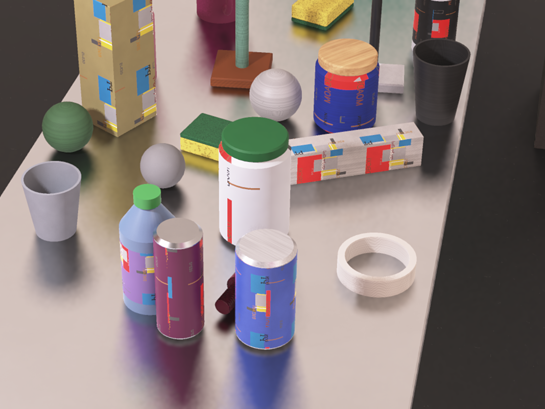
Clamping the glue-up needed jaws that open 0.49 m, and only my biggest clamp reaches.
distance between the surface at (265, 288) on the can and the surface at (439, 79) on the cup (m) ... 0.51
